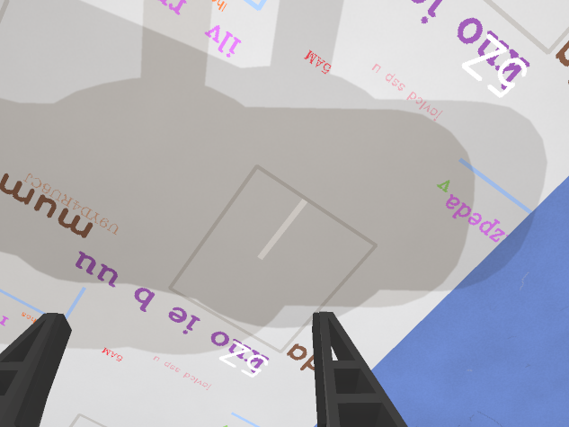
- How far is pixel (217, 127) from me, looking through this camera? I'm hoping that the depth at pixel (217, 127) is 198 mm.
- Approximately 166 mm.
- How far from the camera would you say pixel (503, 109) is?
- 160 mm from the camera.
